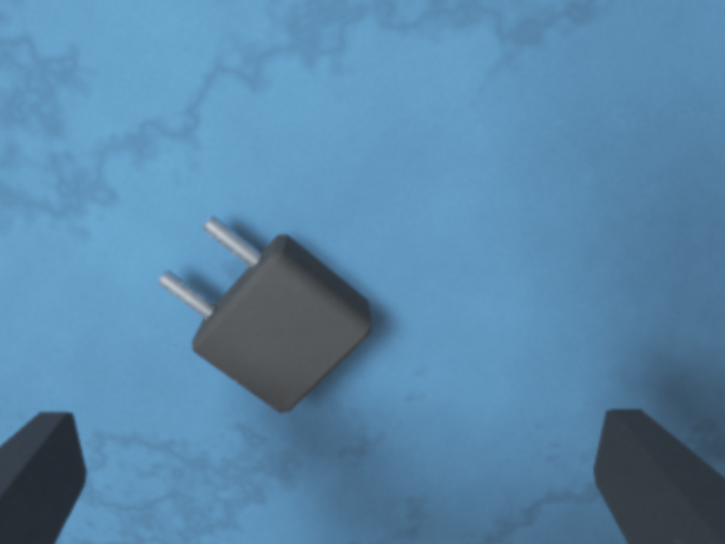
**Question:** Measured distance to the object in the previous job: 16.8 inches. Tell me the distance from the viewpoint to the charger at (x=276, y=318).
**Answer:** 5.2 inches

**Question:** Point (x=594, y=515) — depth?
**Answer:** 7.3 inches

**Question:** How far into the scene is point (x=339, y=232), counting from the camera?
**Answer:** 5.6 inches

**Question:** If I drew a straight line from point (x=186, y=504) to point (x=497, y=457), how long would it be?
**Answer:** 3.9 inches

